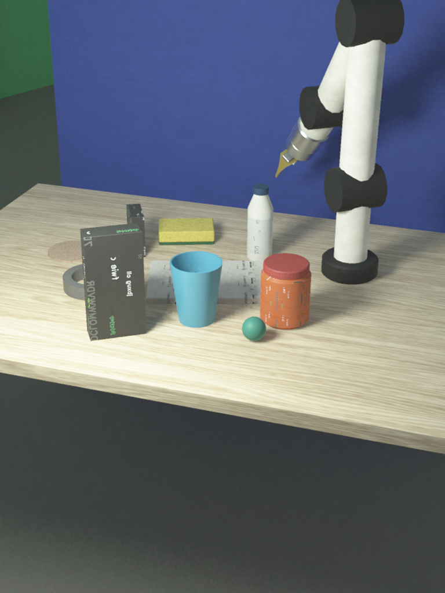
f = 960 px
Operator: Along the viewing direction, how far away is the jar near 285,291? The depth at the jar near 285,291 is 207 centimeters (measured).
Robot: 207 centimeters
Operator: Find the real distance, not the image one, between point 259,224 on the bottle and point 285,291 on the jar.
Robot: 37 centimeters
